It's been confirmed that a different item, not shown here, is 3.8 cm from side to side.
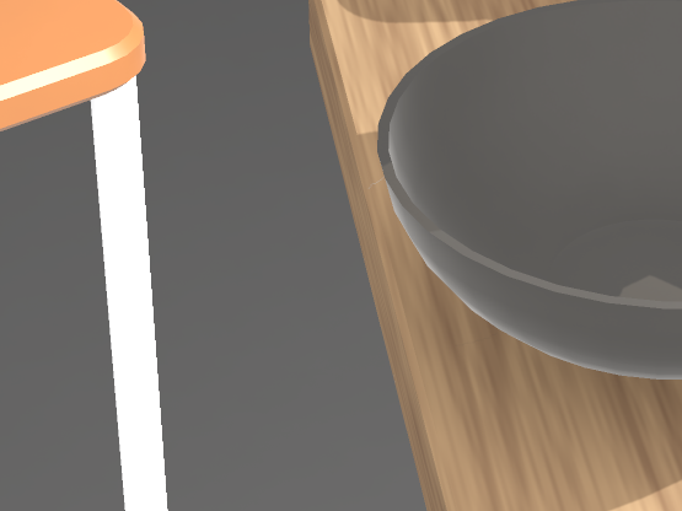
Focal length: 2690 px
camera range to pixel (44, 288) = 218.2 cm.
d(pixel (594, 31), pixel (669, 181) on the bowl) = 4.8 cm.
